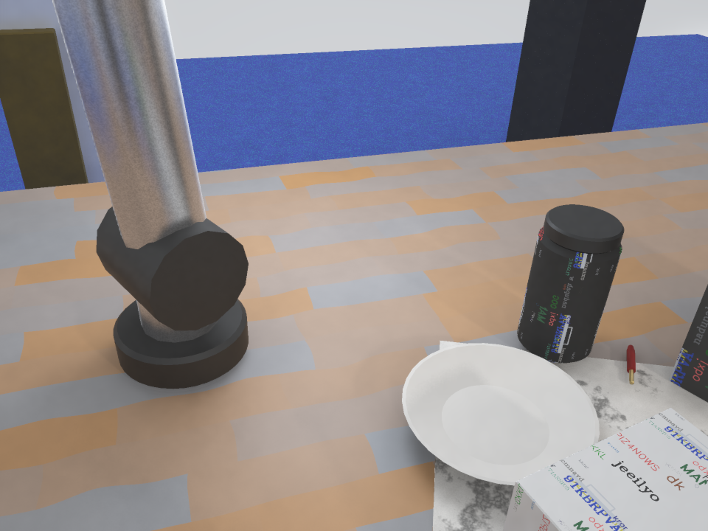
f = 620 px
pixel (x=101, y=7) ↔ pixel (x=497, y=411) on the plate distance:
42.1cm.
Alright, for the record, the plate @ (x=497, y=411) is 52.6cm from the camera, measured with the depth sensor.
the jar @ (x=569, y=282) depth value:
53.3cm.
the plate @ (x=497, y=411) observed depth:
52.6cm.
